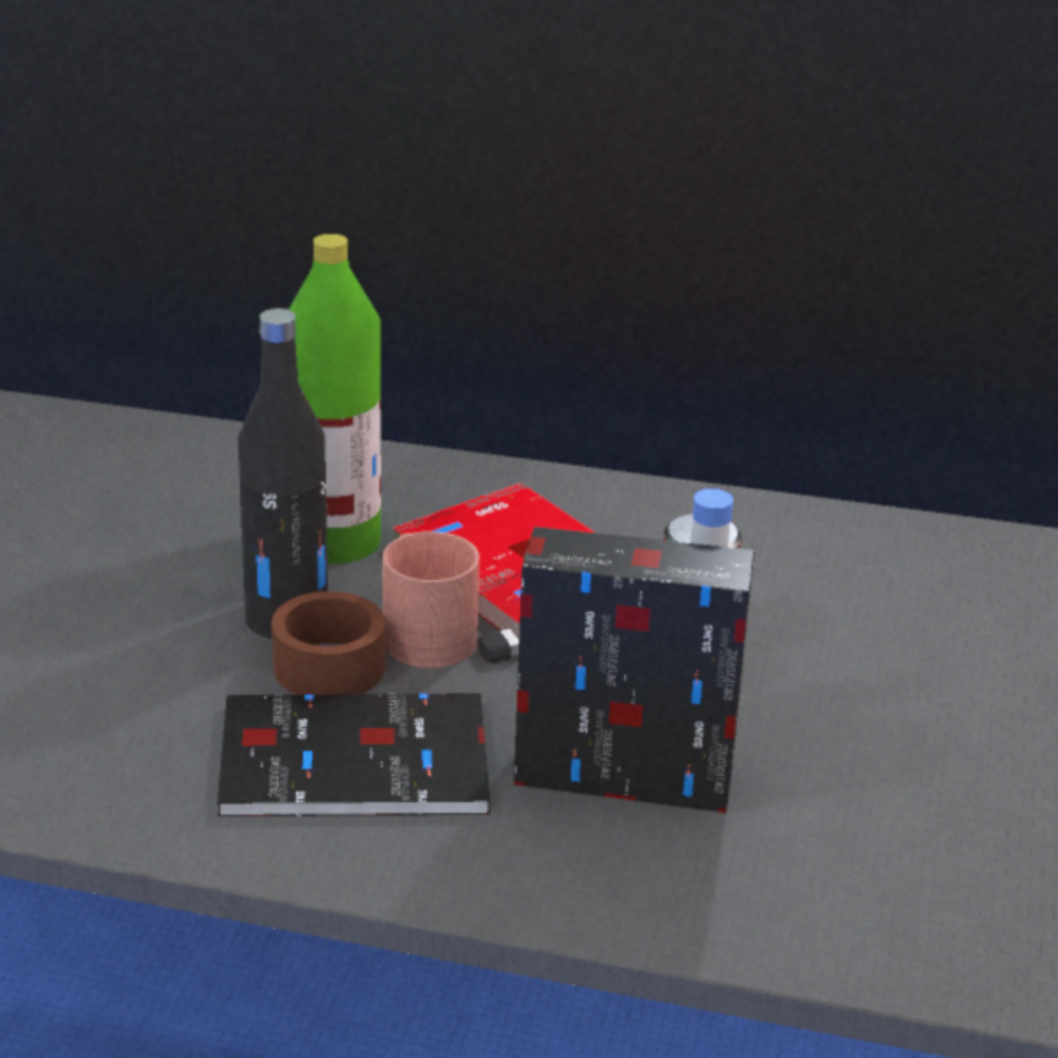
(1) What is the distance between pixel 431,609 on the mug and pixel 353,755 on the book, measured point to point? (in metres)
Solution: 0.17 m
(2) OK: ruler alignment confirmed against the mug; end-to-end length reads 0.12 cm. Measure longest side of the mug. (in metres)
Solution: 0.12 cm can't be right. It looks like about 0.12 m.
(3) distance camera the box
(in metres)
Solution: 1.64 m
